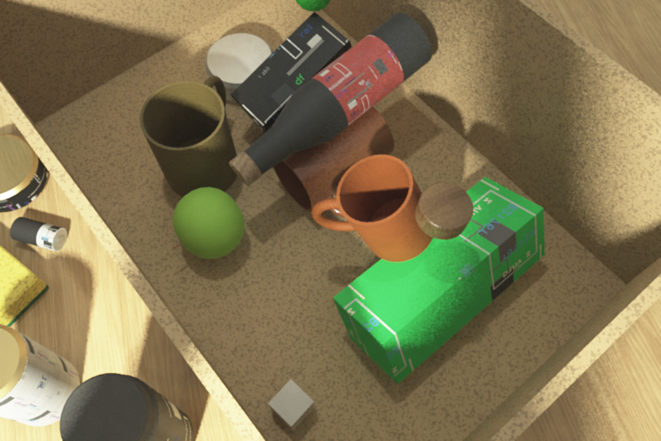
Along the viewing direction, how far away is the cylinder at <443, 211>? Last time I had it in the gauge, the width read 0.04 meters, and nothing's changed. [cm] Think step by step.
Physical span ≈ 4.0 cm (your figure)
Opposite edges: (419, 199), (467, 223)
Span in the image = √((467 - 419)² + (223 - 199)²) = 54 px
Focal length ≈ 600 px
Depth = focal length × physical span / span in the image = 600 × 4.0 / 54 = 44.4 cm
